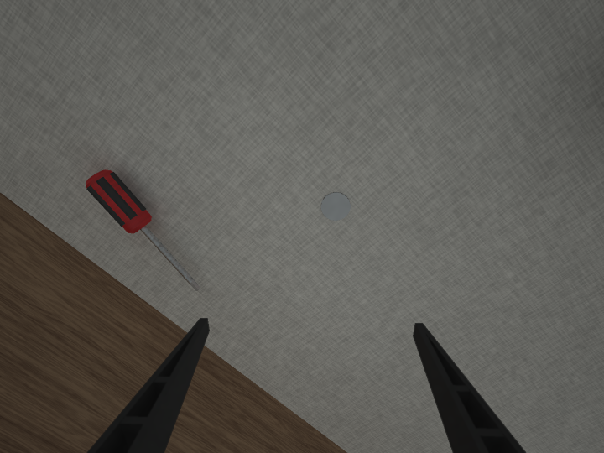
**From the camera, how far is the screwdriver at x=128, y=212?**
24.2 cm

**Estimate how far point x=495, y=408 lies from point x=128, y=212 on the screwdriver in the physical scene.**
40.7 cm

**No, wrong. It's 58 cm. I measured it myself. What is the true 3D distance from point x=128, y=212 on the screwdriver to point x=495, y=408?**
58 cm

